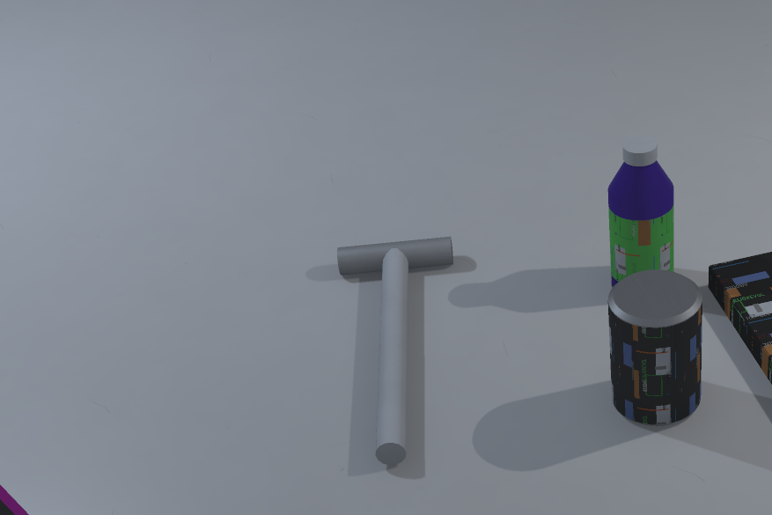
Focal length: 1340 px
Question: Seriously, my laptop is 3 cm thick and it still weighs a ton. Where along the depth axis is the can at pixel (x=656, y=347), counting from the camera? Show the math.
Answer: Actual size ≈ 7.1 cm
Edges: (610, 347), (701, 347)
Size in pixels = 701 - 610 = 91 px
Depth = focal length × actual size / size in pixels = 1340 × 7.1 / 91 = 104.5 cm
